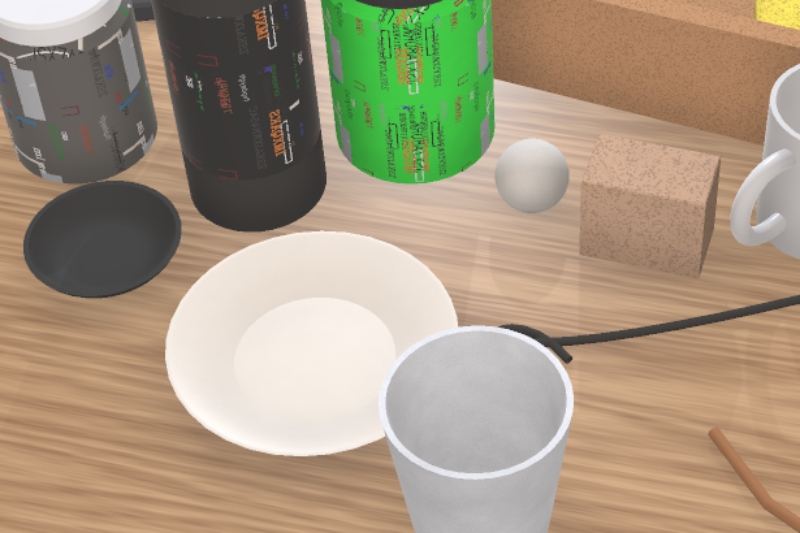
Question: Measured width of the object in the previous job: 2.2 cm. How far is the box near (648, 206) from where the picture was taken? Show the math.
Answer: Physical size ~ 7.0 cm
Edges: (581, 191), (714, 218)
Size in pixels = sqrt((714 - 581)**2 + (218 - 191)**2) = 136 px
Focal length ~ 1880 px
Depth = focal length * physical size / size in pixels = 1880 * 7.0 / 136 = 96.8 cm
